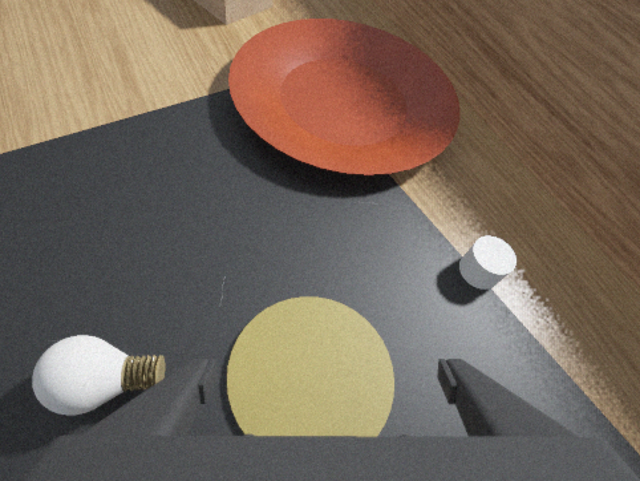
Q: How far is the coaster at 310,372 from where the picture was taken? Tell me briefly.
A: That's 22.9 cm.
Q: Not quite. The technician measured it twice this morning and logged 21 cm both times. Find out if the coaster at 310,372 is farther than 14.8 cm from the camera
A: Yes.
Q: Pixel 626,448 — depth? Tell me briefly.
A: The camera is 21.6 cm from pixel 626,448.
